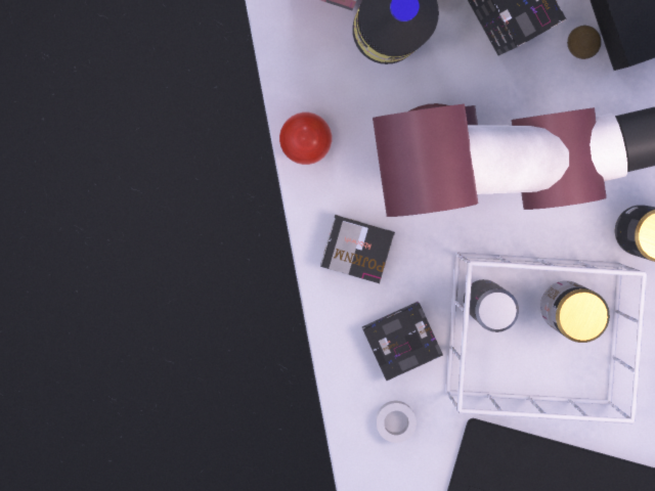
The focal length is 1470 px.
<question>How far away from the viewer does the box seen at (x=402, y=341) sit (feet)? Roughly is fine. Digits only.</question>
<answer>6</answer>
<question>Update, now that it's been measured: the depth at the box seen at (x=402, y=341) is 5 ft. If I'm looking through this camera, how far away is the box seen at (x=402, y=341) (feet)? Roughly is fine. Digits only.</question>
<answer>5</answer>
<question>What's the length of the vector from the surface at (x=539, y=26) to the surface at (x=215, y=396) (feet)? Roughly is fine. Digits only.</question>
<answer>3</answer>
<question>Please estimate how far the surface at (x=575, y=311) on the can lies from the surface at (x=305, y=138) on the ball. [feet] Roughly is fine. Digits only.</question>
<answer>1</answer>
